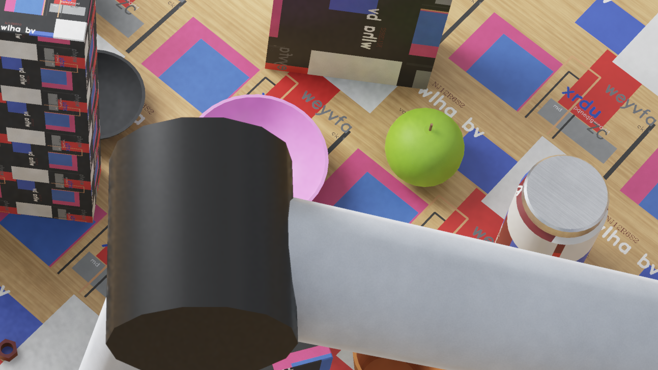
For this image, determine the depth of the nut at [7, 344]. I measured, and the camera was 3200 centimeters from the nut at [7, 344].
I think there's been a mix-up: it looks like 155.3 centimeters, not 3200 centimeters.
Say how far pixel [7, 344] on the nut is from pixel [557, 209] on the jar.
~48.5 centimeters
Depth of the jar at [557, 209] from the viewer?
~151.5 centimeters
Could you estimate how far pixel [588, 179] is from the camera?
~153.1 centimeters
